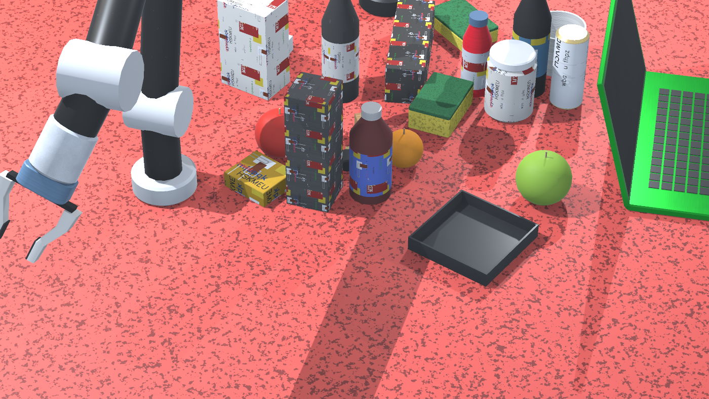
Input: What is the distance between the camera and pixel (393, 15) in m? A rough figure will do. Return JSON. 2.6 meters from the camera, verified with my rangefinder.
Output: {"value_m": 2.6}
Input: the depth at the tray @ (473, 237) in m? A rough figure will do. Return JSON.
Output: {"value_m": 2.2}
